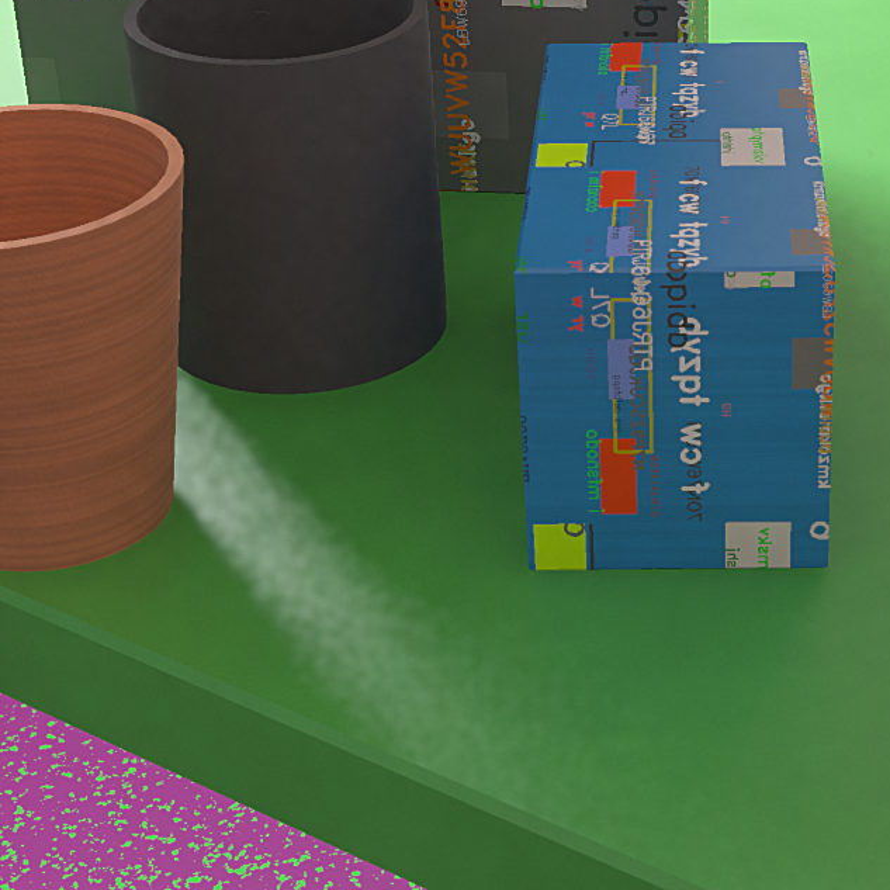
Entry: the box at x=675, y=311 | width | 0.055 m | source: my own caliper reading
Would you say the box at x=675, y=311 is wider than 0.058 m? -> no
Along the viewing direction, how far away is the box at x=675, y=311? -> 0.414 m
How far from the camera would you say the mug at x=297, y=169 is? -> 0.474 m
